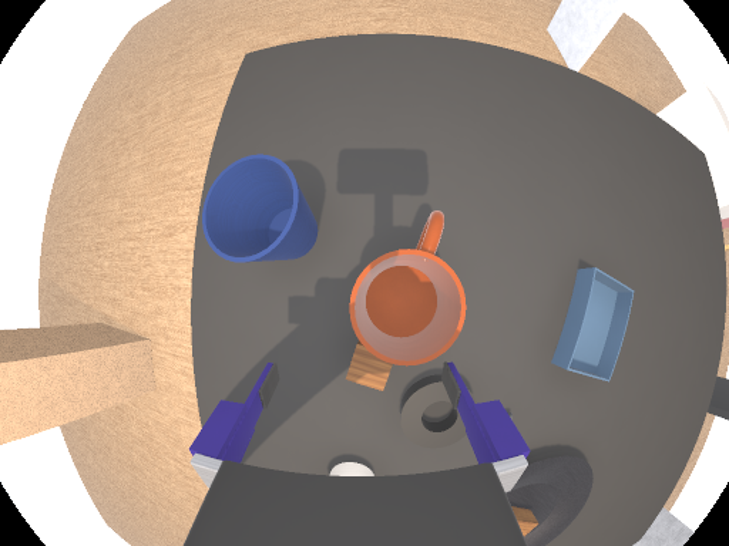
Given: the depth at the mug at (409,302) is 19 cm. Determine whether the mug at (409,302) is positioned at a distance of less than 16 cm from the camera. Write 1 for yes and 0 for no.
0
